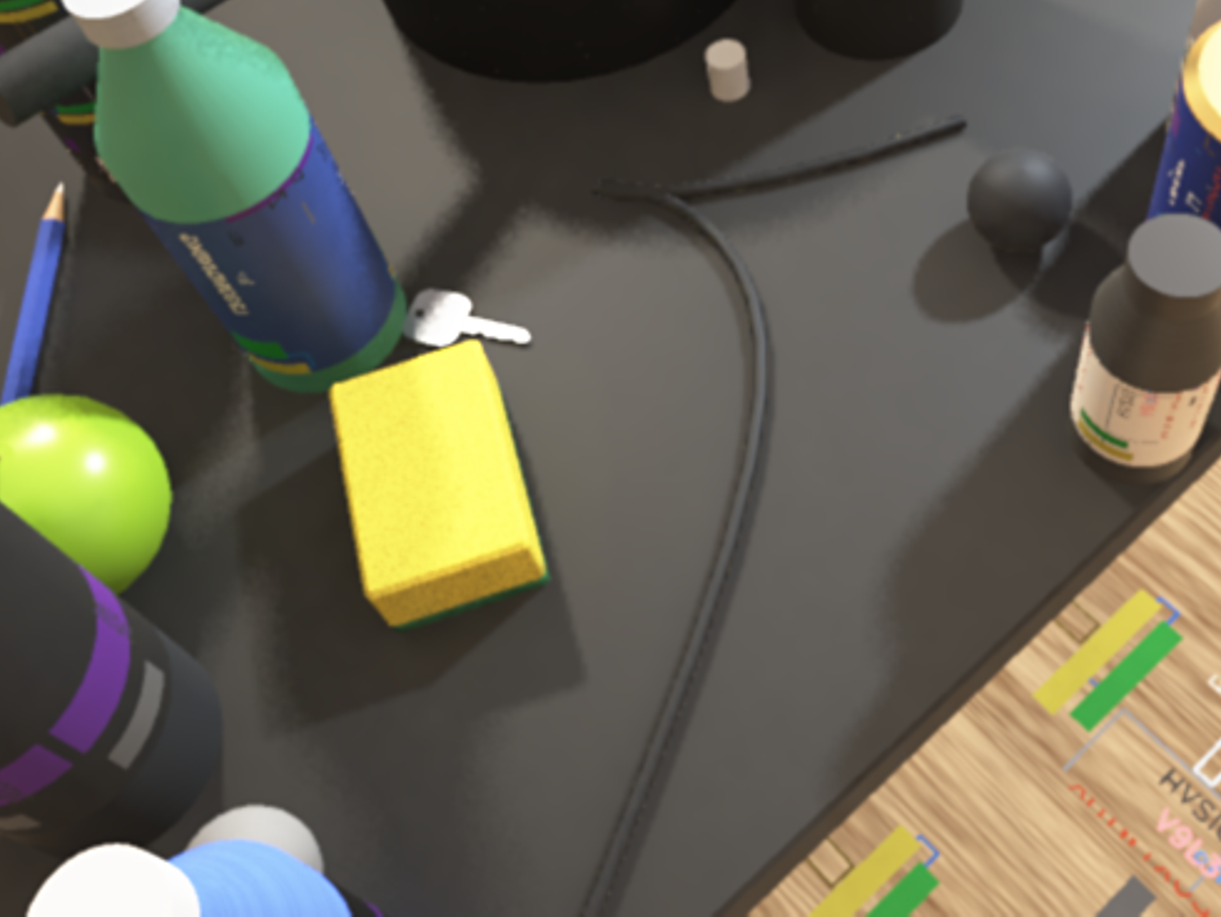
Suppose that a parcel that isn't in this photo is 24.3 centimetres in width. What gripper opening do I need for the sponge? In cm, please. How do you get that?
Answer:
Distance from the camera ≈ 48.4 cm
Edge pixels: (353, 508), (520, 465)
Size in the image = √((520 - 353)² + (508 - 465)²) = 172 px
Focal length ≈ 1400 px
Physical size = distance from the camera · size in the image / focal length = 48.4 · 172 / 1400 = 5.9 cm
